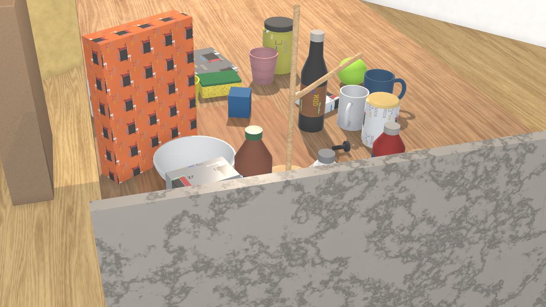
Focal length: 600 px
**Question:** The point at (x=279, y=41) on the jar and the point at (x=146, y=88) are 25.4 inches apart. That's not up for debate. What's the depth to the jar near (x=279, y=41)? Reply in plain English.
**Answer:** 75.3 inches.

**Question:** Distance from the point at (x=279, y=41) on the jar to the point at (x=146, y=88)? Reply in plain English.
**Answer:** 25.4 inches

